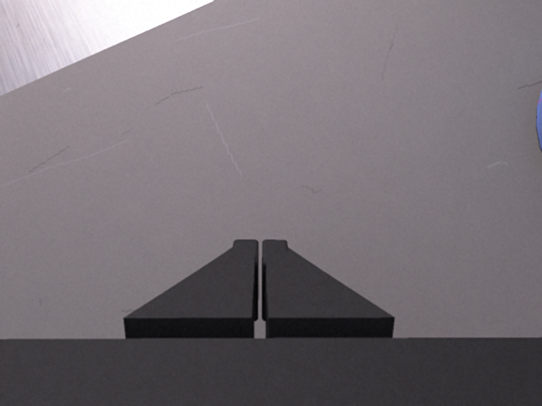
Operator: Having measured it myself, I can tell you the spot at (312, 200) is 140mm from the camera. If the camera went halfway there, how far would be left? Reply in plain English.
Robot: It works out to 70mm.
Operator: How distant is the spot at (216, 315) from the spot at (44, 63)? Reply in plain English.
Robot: I get 165mm.
